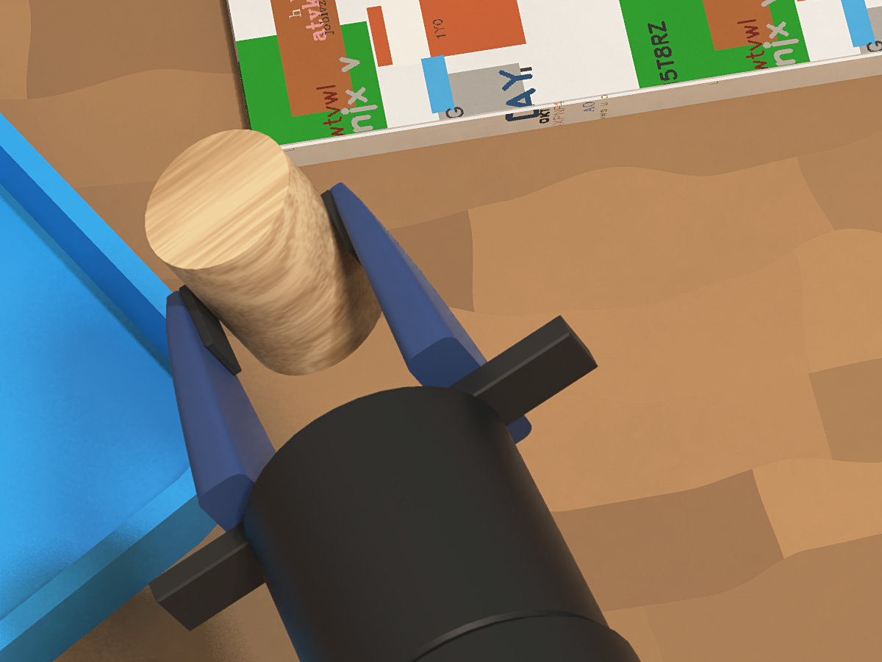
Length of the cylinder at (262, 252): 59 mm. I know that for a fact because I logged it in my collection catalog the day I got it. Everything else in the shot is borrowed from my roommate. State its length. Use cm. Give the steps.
True size = 5.9 cm (given)
So the length is 5.9 cm.
